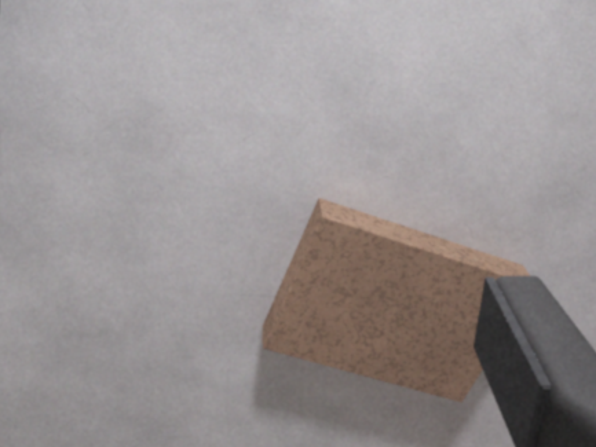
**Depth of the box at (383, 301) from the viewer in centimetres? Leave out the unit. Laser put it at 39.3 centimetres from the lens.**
39.3

